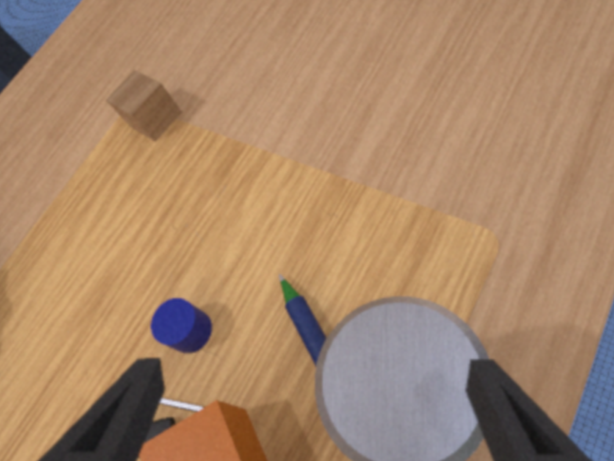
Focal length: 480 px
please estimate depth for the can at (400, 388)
Depth: 17.2 centimeters.

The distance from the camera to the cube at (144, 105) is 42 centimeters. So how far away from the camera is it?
The answer is 42 centimeters.

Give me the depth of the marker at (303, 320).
That's 31.7 centimeters.

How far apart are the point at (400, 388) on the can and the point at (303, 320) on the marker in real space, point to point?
Straight line: 14.4 centimeters.

